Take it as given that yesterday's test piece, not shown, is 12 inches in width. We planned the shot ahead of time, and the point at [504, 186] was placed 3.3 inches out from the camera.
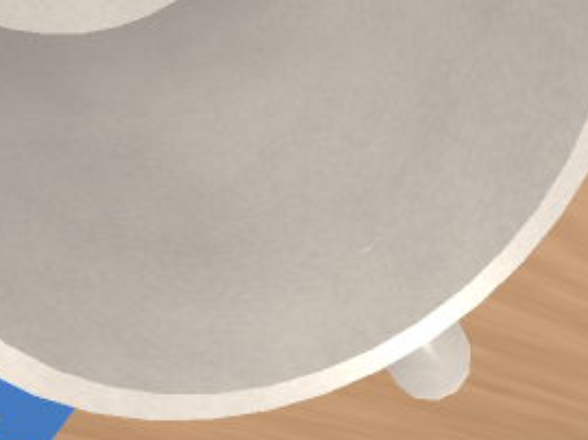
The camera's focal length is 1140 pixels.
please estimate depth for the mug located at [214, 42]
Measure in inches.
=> ~4.8 inches.
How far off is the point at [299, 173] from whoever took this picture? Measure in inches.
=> ~3.9 inches.
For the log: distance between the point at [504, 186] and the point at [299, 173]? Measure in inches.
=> ~0.9 inches.
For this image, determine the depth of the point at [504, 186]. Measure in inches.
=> 3.3 inches.
